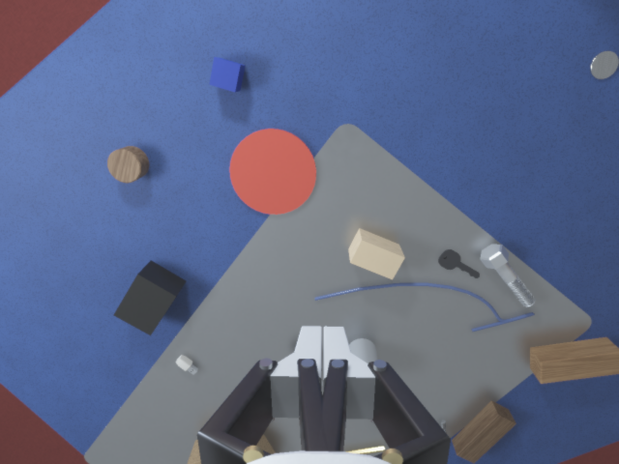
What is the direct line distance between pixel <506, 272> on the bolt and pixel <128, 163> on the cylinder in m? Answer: Around 0.432 m.
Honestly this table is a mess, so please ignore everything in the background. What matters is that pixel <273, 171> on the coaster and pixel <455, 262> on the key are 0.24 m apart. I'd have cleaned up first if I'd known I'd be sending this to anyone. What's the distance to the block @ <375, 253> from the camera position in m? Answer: Depth: 0.438 m.
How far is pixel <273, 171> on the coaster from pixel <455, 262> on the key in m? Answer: It's 0.24 m, as stated.
